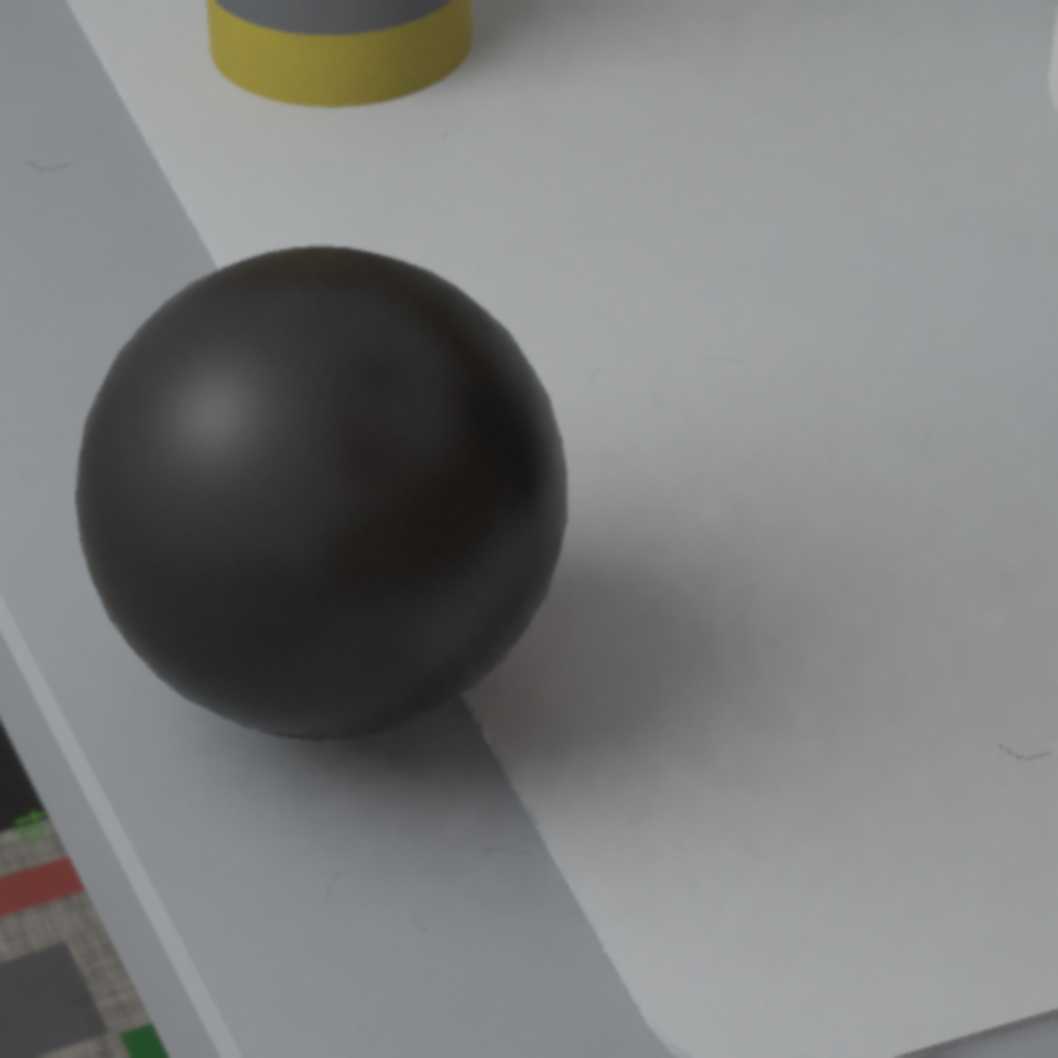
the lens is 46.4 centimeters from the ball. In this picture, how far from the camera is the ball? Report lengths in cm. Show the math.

Depth = 46.4 cm (as stated)
No estimate is needed, so the answer is 46.4 cm.
